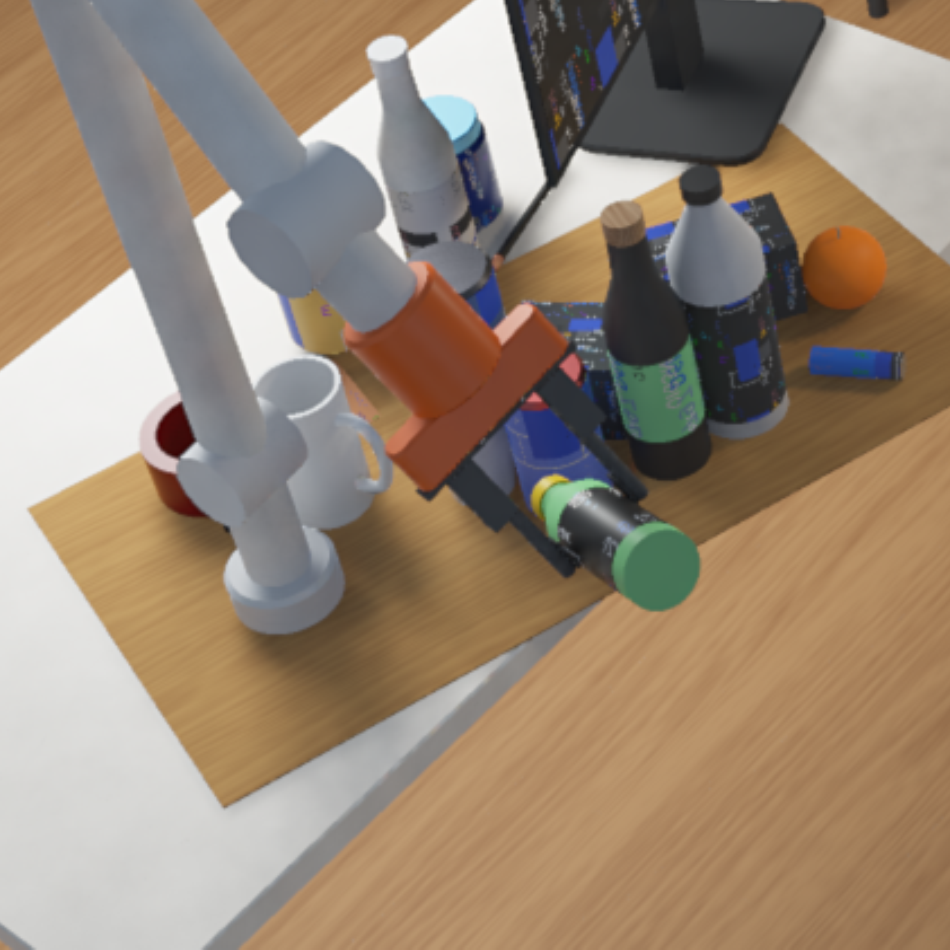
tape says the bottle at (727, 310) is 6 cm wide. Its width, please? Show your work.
Physical span = 6.0 cm (given)
No estimate is needed, so the answer is 6.0 cm.
